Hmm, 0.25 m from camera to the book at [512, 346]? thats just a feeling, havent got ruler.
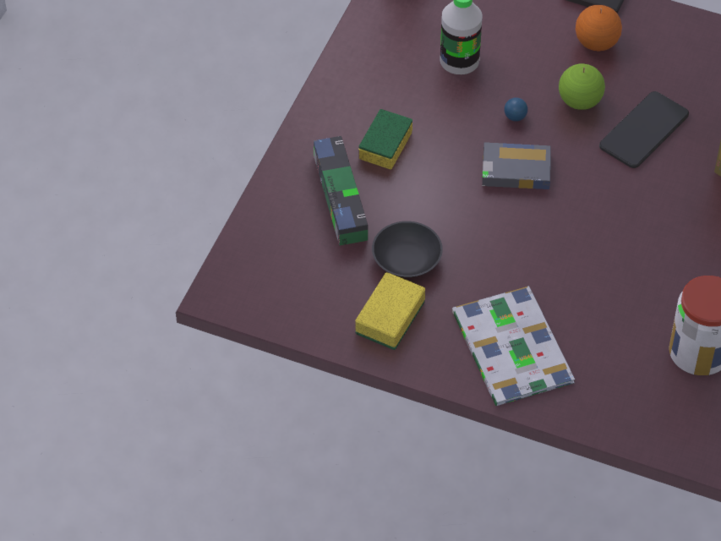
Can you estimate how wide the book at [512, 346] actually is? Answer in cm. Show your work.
Distance from the camera ≈ 307.7 cm
Edges: (476, 362), (549, 328)
Size in the image = √((549 - 476)² + (362 - 328)²) = 81 px
Focal length ≈ 2120 px
Actual size = distance from the camera · size in the image / focal length = 307.7 · 81 / 2120 = 11.8 cm
